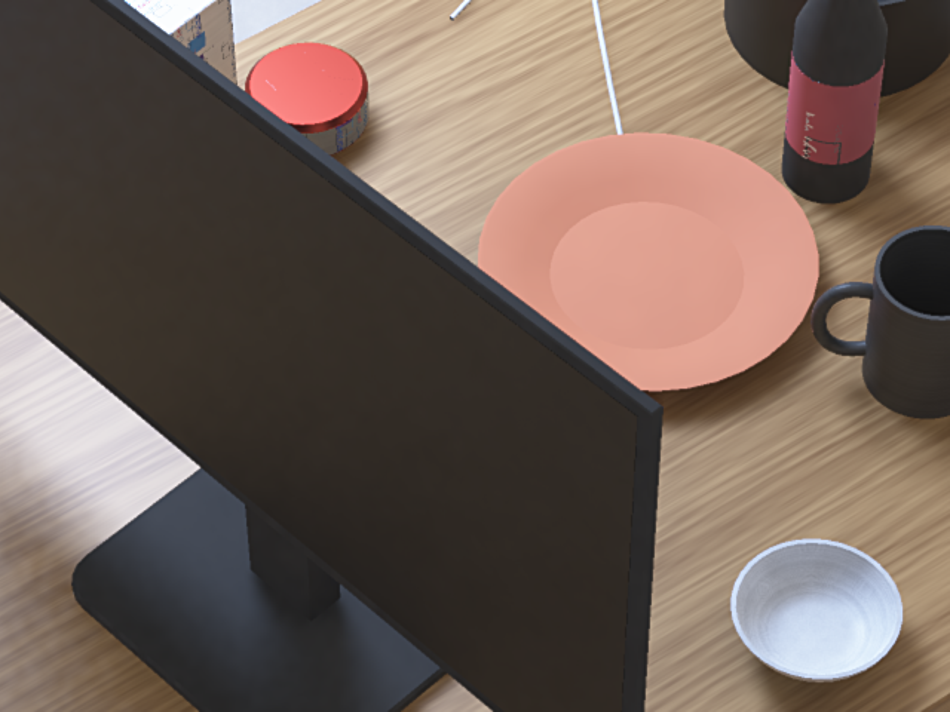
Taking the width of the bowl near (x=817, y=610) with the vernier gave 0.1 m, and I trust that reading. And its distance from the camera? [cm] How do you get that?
Actual size = 10.0 cm (your figure)
Endpoints: (741, 572), (889, 646)
Size in the image = √((889 - 741)² + (646 - 572)²) = 165 px
Focal length ≈ 3610 px
Depth = focal length · actual size / size in the image = 3610 · 10.0 / 165 = 218.8 cm
